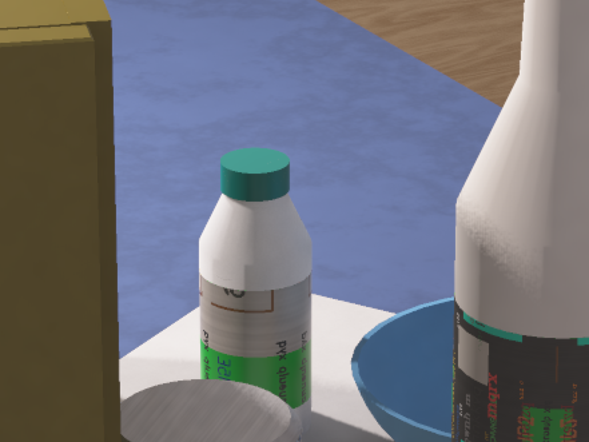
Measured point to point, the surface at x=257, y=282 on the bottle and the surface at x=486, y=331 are 23 cm apart.
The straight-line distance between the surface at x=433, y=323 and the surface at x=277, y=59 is 46 cm.
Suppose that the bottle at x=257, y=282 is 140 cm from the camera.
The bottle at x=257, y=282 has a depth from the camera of 140 cm.
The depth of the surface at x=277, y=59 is 187 cm.
